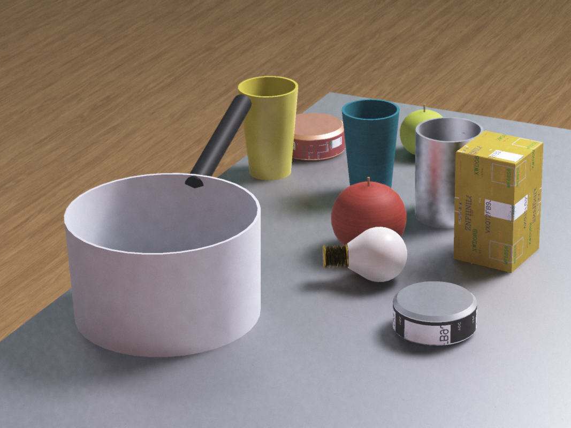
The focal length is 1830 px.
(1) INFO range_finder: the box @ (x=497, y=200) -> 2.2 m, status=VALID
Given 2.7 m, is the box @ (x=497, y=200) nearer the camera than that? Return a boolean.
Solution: True
